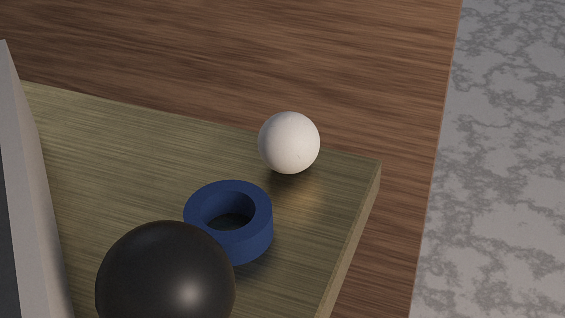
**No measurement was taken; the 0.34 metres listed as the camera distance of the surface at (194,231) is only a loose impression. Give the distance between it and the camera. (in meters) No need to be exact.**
~0.31 metres

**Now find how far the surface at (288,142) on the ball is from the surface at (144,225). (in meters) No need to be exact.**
~0.12 metres

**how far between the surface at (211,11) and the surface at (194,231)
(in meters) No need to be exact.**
~0.48 metres

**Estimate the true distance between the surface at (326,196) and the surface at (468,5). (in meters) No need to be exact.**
~1.63 metres

